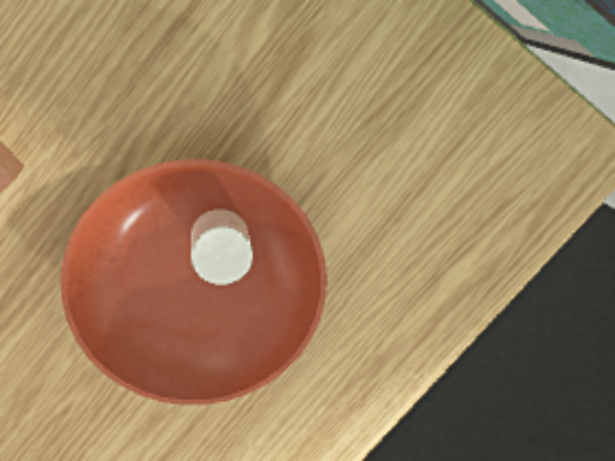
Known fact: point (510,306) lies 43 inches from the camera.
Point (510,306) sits 43 inches from the camera.
